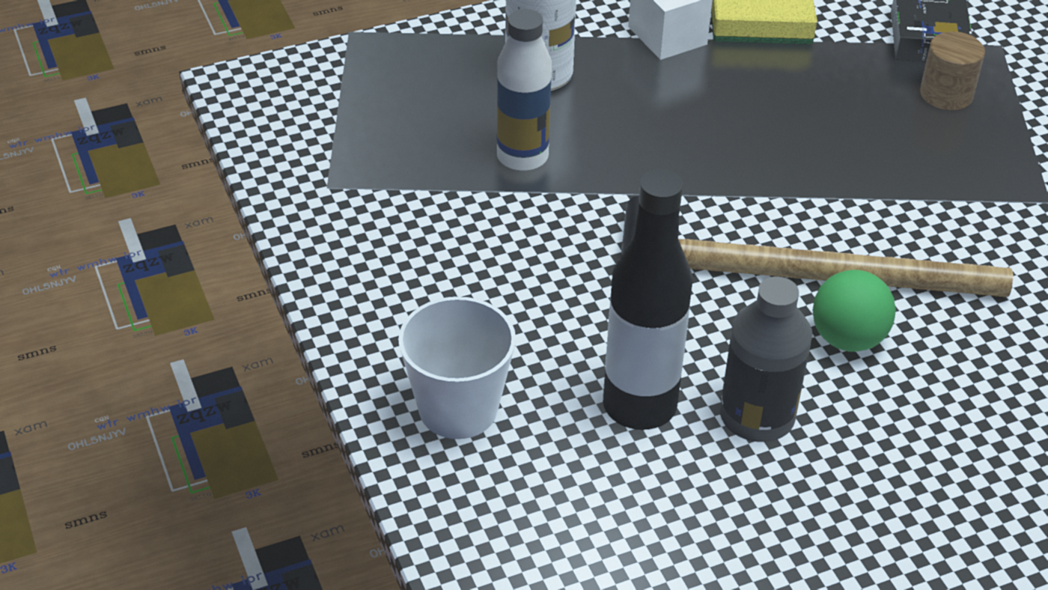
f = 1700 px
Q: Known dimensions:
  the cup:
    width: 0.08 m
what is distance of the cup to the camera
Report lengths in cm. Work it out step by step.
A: Actual size ≈ 8.0 cm (given)
Opposite edges: (409, 381), (513, 350)
Size in pixels = √((513 - 409)² + (381 - 350)²) = 109 px
Distance = focal length × actual size / size in pixels = 1700 × 8.0 / 109 = 124.8 cm
